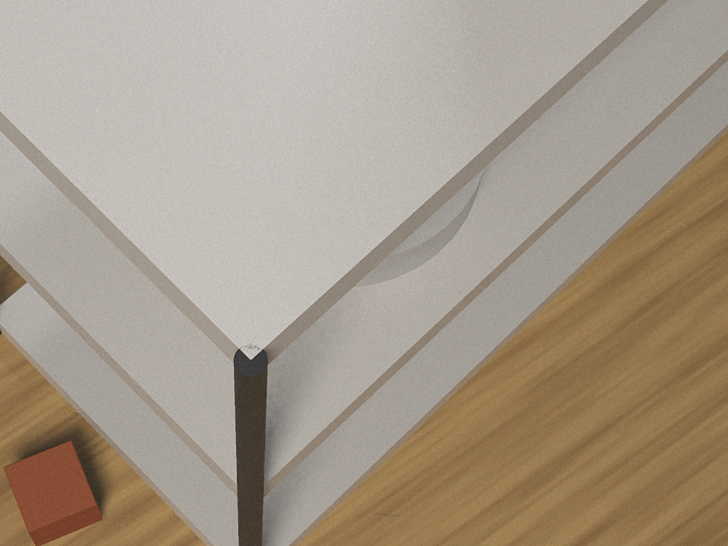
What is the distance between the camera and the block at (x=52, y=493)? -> I'd say 69.9 centimeters.
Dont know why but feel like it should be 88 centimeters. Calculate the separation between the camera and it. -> It's about 69.9 centimeters away.
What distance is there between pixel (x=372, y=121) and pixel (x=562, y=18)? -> It comes to 6.3 centimeters.
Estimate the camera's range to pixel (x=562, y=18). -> Around 47.2 centimeters.
